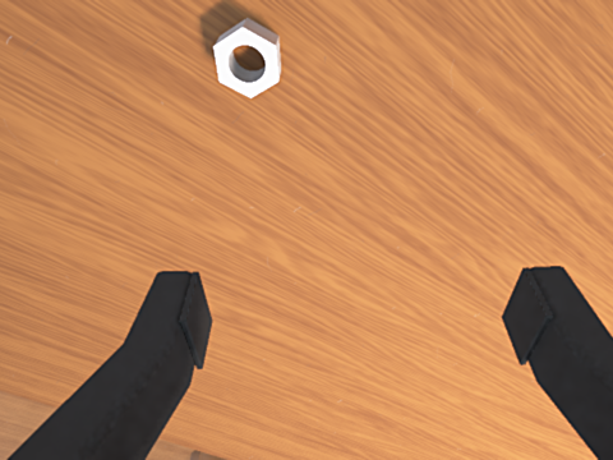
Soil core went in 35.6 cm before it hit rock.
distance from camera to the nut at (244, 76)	19.7 cm.
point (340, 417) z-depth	41.4 cm.
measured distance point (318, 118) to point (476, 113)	7.6 cm.
